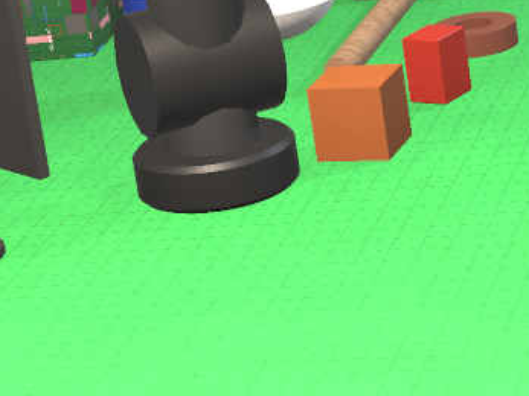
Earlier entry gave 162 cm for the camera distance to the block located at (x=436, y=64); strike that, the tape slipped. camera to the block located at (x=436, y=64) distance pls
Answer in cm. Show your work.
Actual span ~ 4.9 cm
Edge pixels: (405, 68), (467, 60)
Span in the image = sqrt((467 - 405)**2 + (68 - 60)**2) = 63 px
Focal length ~ 2560 px
Distance = focal length * actual span / span in the image = 2560 * 4.9 / 63 = 199.1 cm
